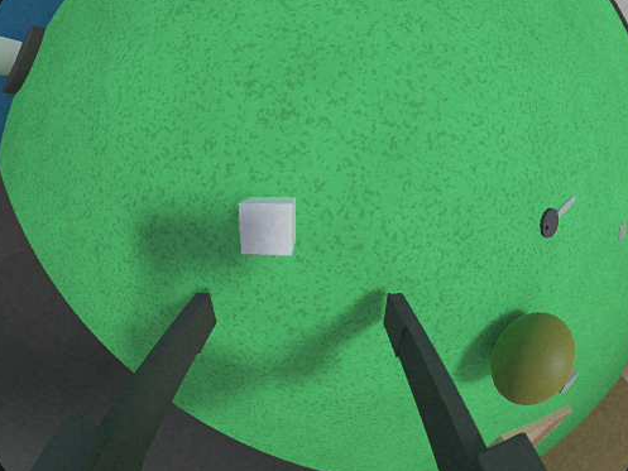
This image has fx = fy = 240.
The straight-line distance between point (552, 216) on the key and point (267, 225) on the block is 17.7 cm.
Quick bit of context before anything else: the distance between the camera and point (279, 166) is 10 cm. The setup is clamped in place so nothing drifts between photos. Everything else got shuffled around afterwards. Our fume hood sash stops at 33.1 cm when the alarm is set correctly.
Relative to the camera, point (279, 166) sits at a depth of 10 cm.
